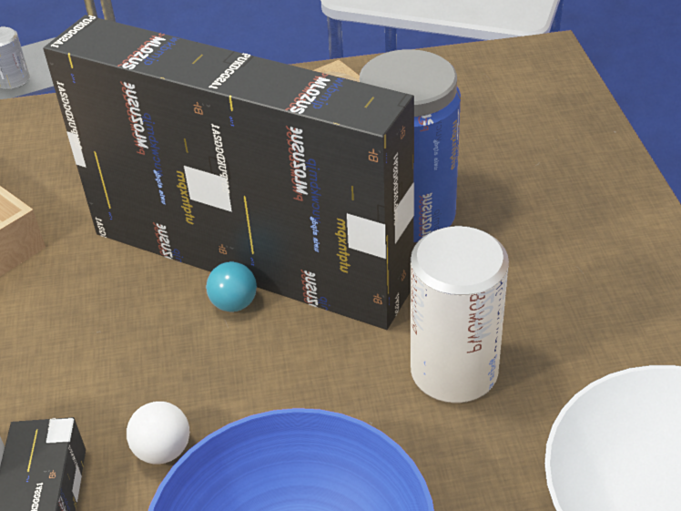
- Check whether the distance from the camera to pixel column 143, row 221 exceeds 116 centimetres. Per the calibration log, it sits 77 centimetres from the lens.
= no
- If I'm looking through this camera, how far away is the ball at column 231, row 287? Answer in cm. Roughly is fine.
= 72
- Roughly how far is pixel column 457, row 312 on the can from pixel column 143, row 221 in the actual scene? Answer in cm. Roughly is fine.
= 28
